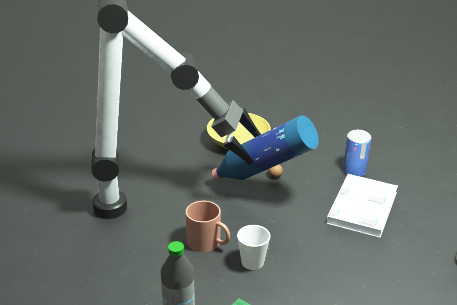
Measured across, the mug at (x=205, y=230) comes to 9 centimeters.
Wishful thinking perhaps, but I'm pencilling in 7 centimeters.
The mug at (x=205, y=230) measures 9 centimeters across.
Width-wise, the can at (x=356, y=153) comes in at 6 centimeters.
